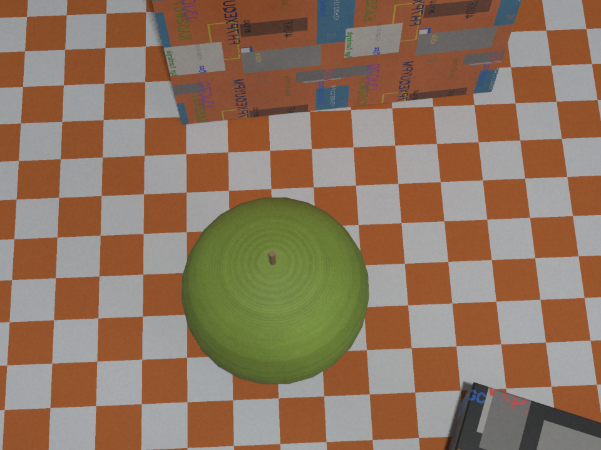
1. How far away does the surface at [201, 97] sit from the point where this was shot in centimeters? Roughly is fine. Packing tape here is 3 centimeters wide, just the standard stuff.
51 centimeters.
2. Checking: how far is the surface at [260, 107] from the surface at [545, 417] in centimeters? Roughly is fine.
20 centimeters.
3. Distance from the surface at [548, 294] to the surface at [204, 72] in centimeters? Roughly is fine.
19 centimeters.
